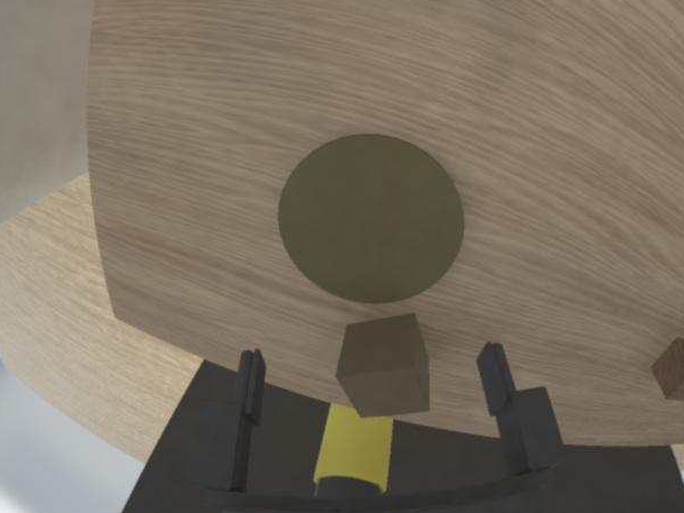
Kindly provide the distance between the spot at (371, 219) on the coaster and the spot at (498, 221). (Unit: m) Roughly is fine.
Around 0.07 meters.
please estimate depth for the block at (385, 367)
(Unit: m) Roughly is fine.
Around 0.18 meters.
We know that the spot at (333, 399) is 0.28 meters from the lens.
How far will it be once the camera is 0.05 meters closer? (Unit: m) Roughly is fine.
0.23 meters.
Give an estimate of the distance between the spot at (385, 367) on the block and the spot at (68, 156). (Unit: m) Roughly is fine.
Around 0.61 meters.
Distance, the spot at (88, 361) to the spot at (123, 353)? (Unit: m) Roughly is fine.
Around 0.63 meters.
